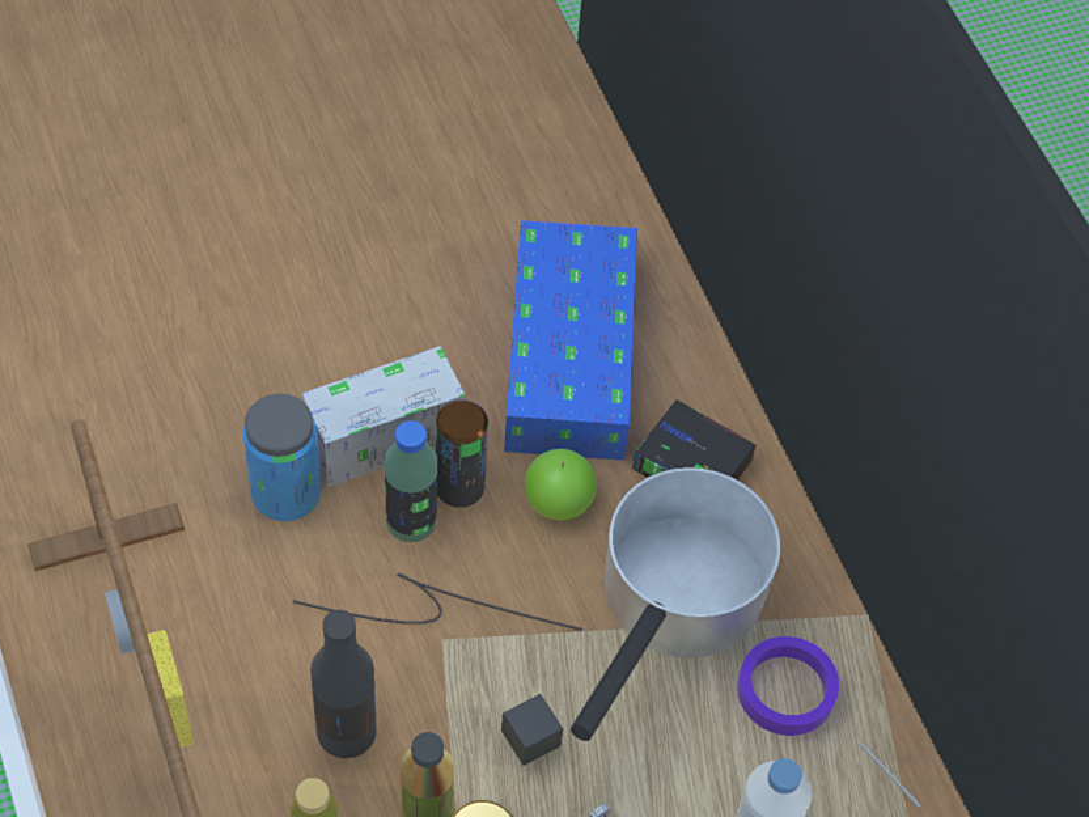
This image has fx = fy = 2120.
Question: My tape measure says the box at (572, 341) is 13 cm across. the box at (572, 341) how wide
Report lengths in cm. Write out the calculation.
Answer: Physical size ≈ 13.0 cm, as given
So the width is 13.0 cm.
